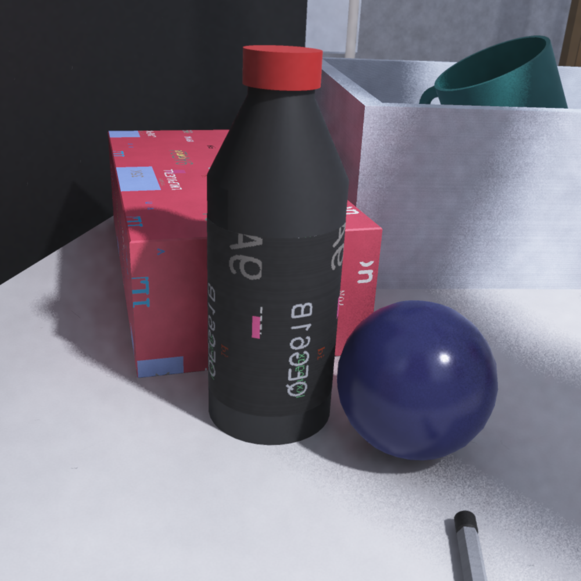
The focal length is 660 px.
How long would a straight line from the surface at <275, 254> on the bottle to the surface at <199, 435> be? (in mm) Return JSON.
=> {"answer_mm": 94}
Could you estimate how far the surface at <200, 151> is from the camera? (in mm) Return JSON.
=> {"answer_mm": 471}
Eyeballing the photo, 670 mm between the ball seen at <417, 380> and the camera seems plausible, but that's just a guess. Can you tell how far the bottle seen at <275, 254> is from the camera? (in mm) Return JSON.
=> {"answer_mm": 253}
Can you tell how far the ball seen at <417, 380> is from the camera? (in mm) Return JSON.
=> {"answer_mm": 249}
